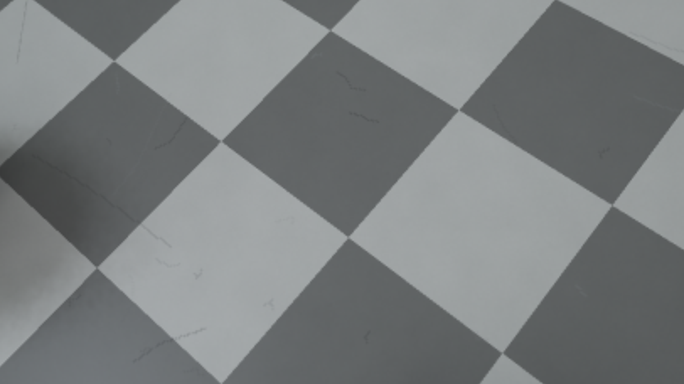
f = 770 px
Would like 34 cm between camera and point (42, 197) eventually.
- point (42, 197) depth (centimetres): 26
